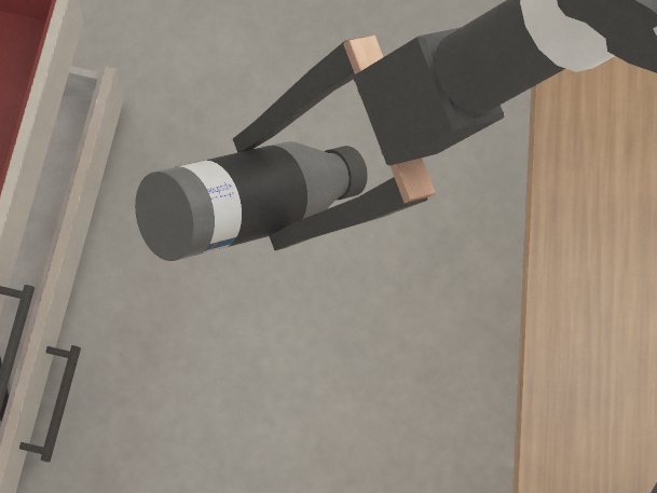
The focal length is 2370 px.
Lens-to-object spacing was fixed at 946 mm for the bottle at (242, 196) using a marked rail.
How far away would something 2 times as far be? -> 1892 mm
